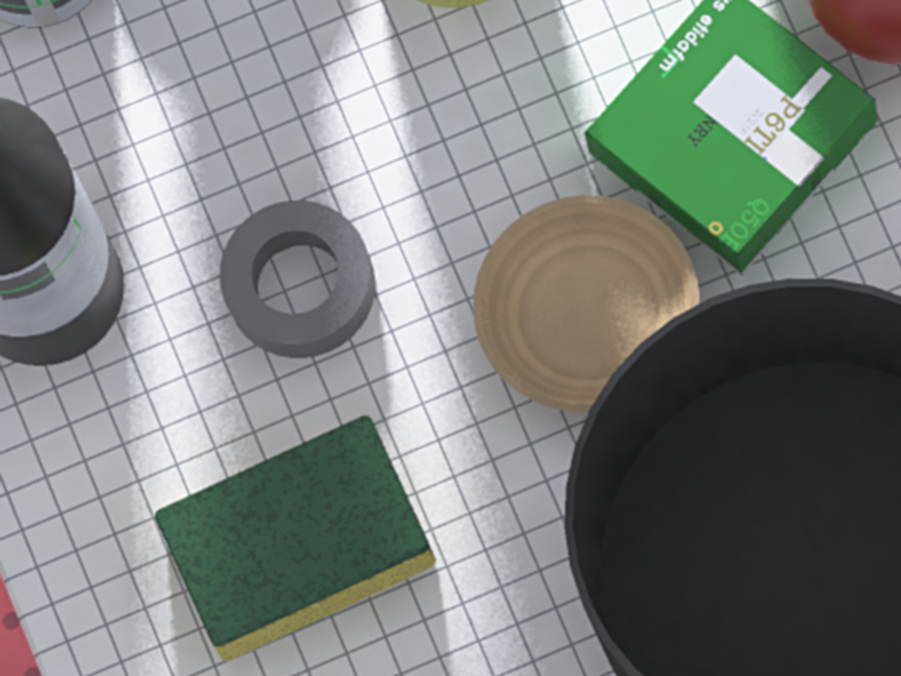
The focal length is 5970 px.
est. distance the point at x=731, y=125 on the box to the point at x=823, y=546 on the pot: 0.16 m
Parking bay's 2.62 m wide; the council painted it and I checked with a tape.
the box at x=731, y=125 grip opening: 0.08 m
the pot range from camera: 2.19 m
